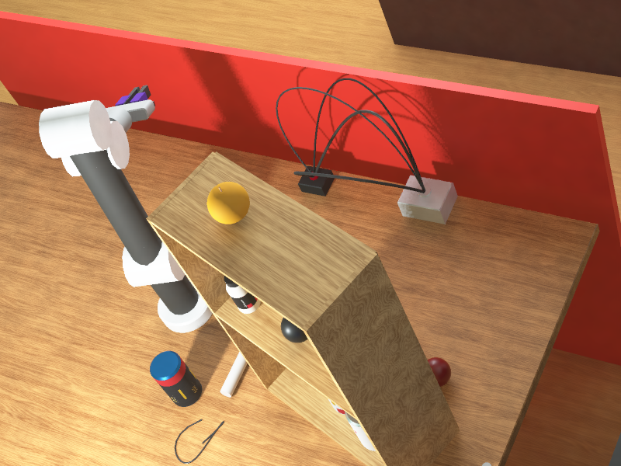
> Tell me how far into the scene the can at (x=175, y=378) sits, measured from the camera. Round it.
About 8 feet from the camera.
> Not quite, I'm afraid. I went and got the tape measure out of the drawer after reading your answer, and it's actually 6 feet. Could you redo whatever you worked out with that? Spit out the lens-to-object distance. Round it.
The stated value is 6 feet.
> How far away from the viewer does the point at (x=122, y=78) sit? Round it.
The camera is 7 feet from the point at (x=122, y=78).
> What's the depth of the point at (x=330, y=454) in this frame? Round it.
It's 6 feet away.
